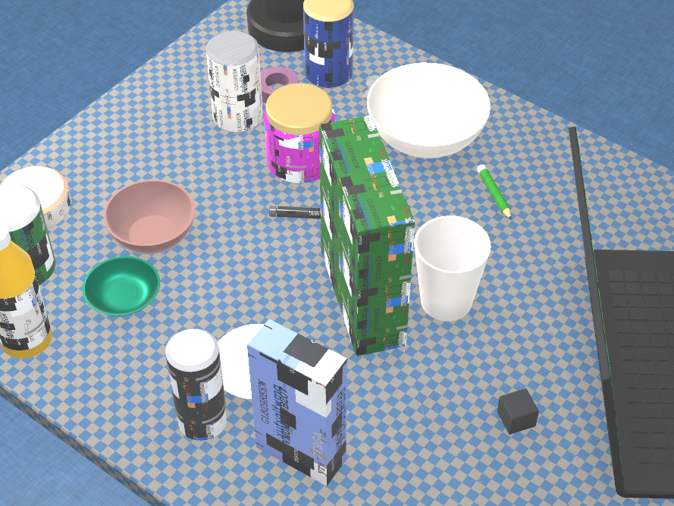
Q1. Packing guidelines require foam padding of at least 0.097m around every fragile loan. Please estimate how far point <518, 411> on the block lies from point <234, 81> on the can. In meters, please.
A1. Between point <518, 411> on the block and point <234, 81> on the can, the distance is 0.56m.

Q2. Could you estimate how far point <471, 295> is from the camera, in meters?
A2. The z-distance from the camera to point <471, 295> is 1.4m.

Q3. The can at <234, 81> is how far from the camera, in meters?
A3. In camera coordinates, the can at <234, 81> has a depth of 1.56m.

